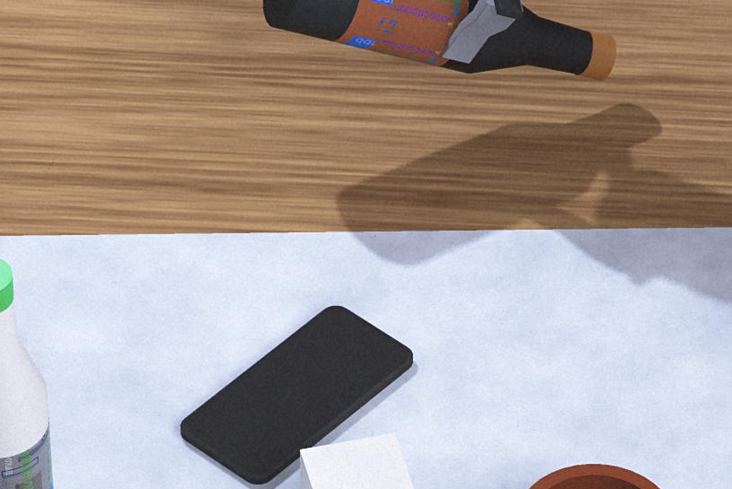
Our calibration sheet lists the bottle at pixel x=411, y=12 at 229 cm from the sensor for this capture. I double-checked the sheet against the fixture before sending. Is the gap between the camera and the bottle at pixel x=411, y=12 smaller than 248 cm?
Yes.
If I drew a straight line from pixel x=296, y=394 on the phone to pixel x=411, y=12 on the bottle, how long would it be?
Straight line: 21 cm.
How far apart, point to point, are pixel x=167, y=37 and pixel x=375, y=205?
17 cm
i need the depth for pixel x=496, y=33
The depth is 231 cm.
